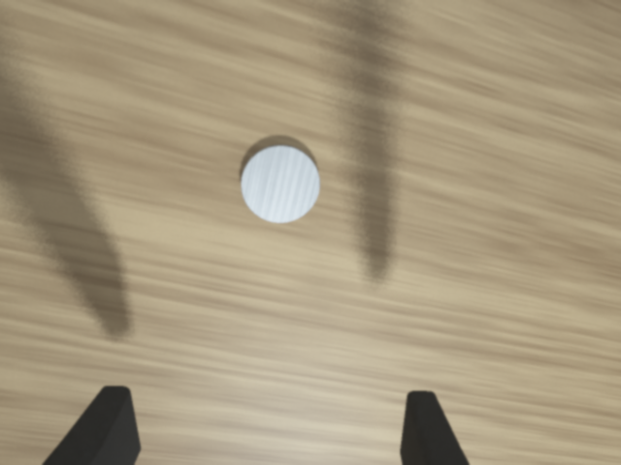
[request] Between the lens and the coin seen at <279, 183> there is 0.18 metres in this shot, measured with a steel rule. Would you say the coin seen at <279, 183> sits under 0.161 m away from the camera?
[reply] nope
